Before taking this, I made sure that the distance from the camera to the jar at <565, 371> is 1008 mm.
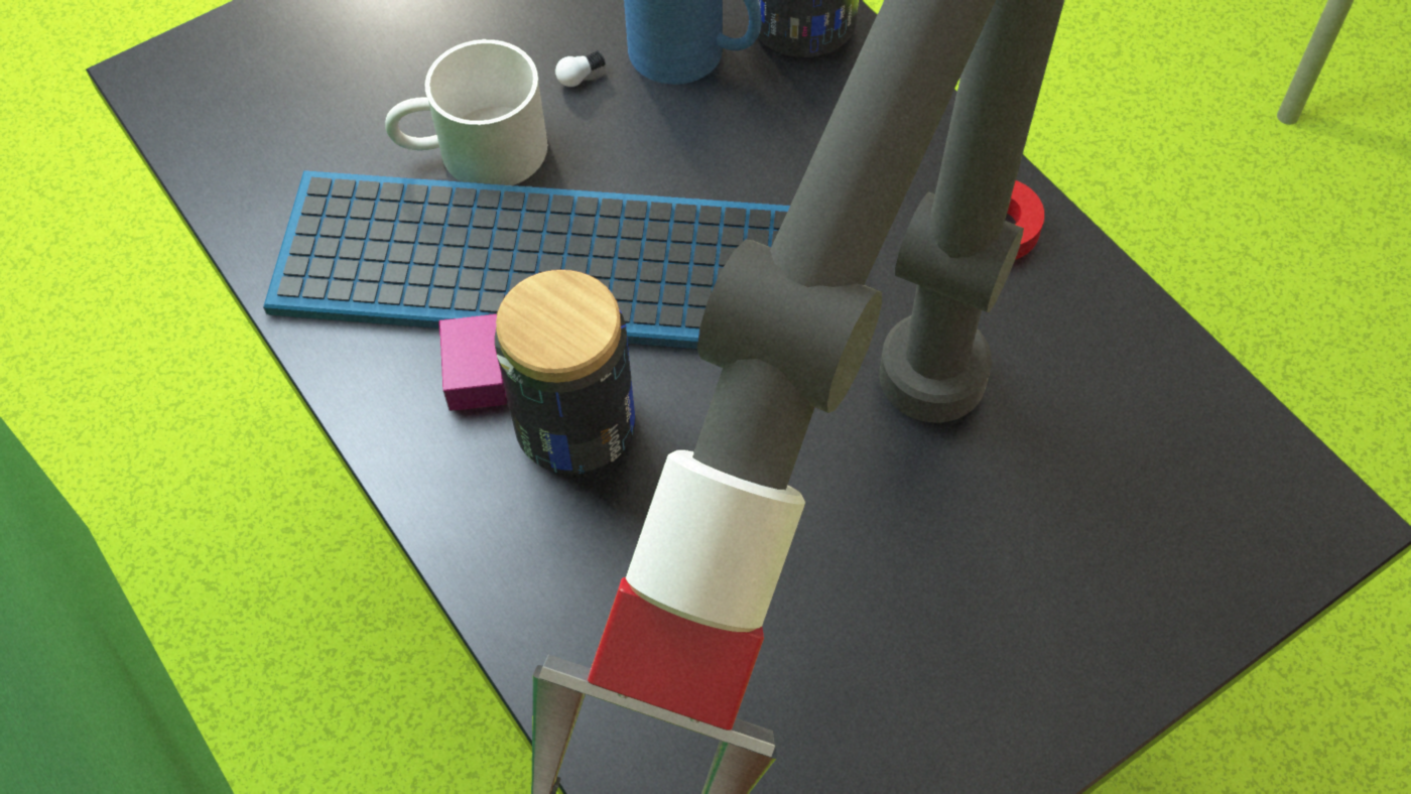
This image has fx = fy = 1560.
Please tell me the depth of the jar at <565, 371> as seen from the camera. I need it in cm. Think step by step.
Distance = 100.8 cm (your figure)
So the depth is 100.8 cm.
